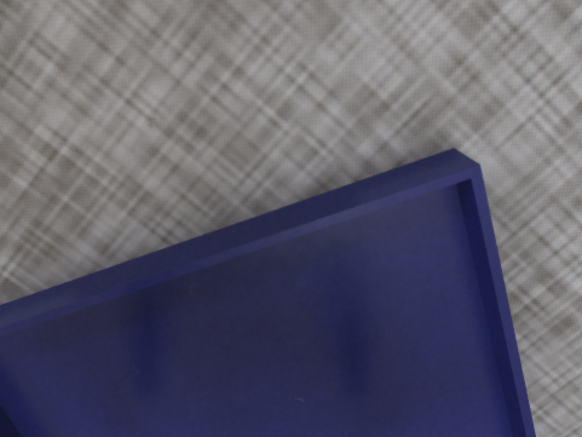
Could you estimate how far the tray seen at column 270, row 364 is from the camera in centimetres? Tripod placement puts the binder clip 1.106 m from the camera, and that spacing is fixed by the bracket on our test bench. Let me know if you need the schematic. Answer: 13.6 centimetres
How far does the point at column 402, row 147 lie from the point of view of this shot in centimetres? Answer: 12.2 centimetres
